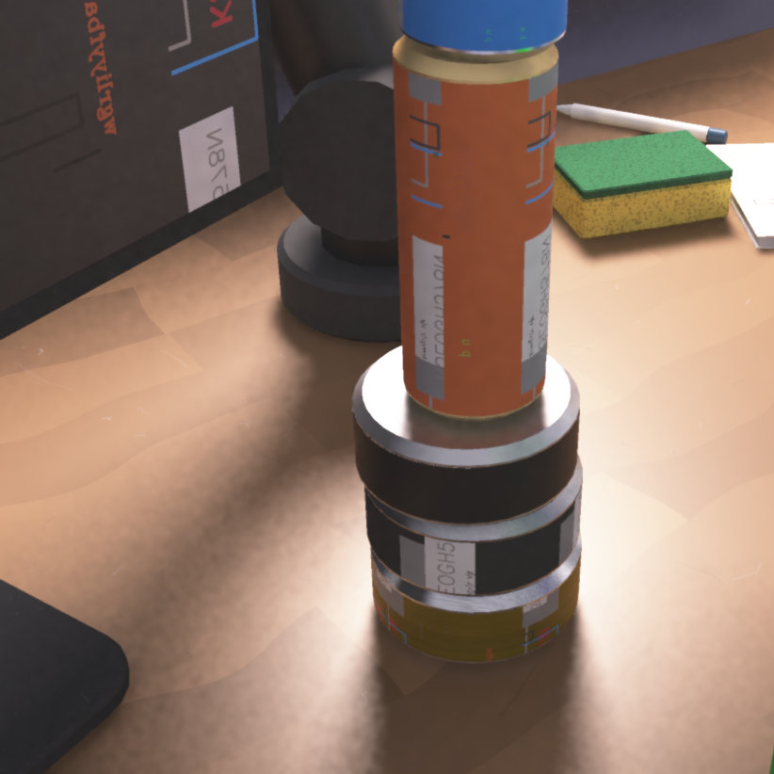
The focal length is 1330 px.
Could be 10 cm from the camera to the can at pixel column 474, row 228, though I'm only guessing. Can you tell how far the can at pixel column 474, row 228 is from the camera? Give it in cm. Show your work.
Actual span ≈ 5.1 cm
Endpoints: (397, 226), (550, 232)
Apparent span = √((550 − 397)² + (232 − 226)²) = 153 px
Depth = focal length × actual span / apparent span = 1330 × 5.1 / 153 = 44.3 cm
